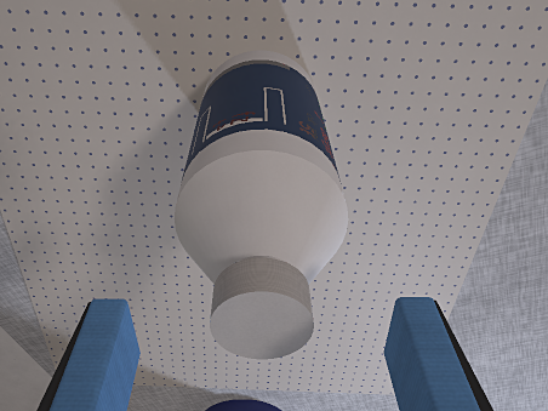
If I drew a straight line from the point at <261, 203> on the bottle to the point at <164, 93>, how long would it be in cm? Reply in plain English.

Roughly 13.3 centimeters.

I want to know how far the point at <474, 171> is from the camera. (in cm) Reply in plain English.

I'd say 28.4 centimeters.

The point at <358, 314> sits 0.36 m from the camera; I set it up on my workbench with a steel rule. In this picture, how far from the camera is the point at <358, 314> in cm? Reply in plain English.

From what you told me, 36 centimeters.

